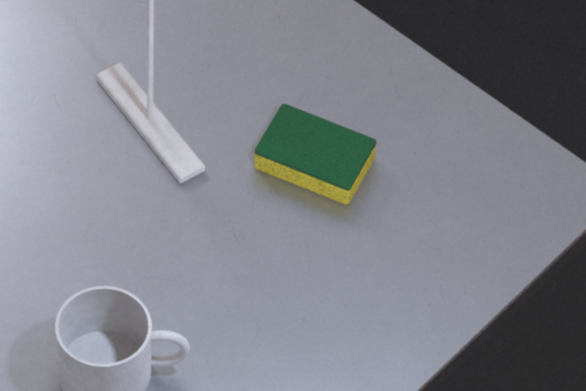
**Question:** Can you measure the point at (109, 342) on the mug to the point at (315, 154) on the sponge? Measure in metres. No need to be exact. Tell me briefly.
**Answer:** Around 0.3m, point to point.

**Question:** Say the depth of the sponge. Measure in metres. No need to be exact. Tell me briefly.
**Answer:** Somewhere near 3.2m.

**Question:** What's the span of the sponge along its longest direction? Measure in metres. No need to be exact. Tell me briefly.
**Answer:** It's about 0.1m long.

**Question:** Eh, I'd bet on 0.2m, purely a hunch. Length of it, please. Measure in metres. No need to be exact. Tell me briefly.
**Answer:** Looks like 0.1m.

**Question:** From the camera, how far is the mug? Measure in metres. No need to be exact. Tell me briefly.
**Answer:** The camera is 3.1m from the mug.

